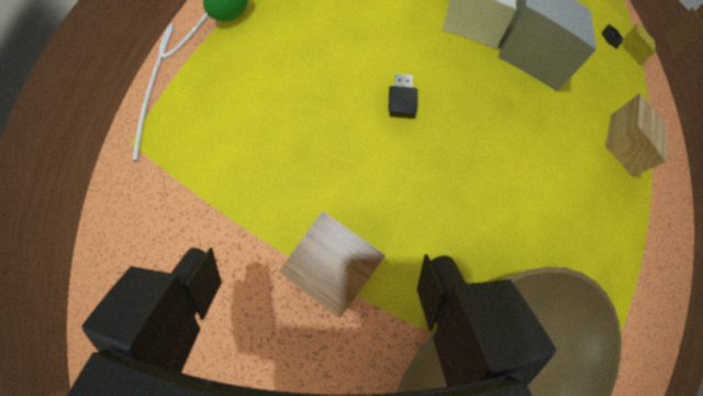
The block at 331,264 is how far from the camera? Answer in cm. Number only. 11.8
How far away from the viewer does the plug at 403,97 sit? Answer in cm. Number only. 16.3
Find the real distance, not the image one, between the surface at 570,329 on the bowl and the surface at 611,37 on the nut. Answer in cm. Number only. 30.6
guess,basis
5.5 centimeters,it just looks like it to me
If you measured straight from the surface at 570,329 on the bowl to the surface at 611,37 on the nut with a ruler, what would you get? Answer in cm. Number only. 30.6
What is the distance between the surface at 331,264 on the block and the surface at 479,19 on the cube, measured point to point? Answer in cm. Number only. 19.5
